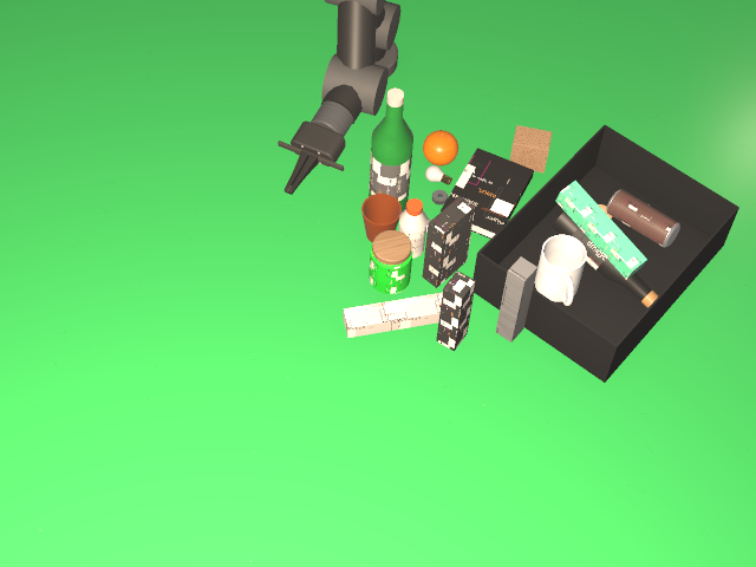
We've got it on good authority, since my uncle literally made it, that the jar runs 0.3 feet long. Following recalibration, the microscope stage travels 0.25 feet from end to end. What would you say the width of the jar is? 0.2 feet.
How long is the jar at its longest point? 0.3 feet.
